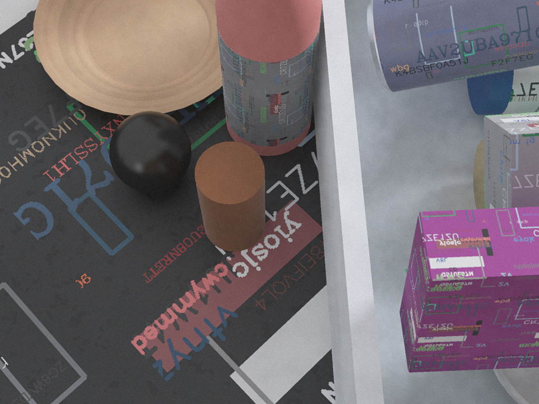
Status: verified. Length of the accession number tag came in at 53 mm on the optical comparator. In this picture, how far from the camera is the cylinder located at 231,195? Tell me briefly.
It's 504 mm away.

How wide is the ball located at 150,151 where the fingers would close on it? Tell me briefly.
It measures about 55 mm.

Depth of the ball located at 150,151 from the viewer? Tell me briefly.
Somewhere near 547 mm.

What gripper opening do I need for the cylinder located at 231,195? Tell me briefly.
Close to 42 mm.

